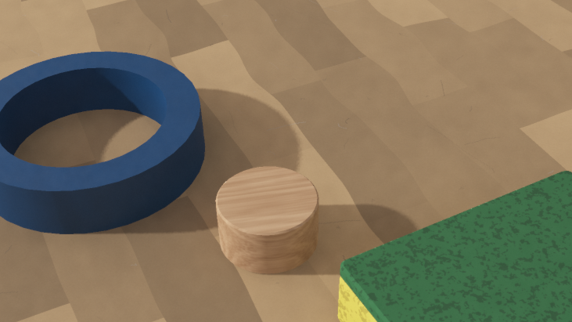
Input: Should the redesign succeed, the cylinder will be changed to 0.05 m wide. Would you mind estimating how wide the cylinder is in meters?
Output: Approximately 0.039 m.
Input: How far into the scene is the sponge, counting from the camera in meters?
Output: Approximately 0.25 m.
